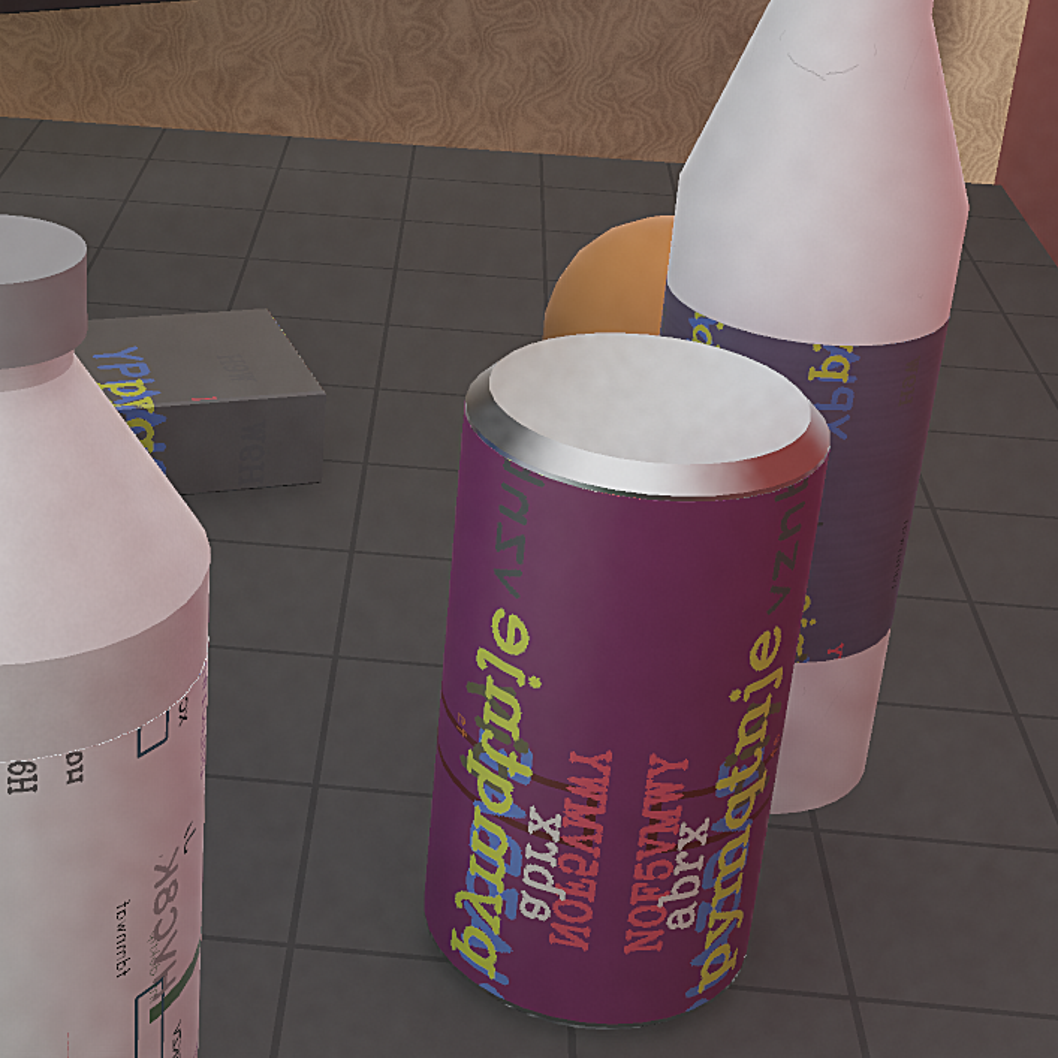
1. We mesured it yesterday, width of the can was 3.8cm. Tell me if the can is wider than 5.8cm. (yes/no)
No
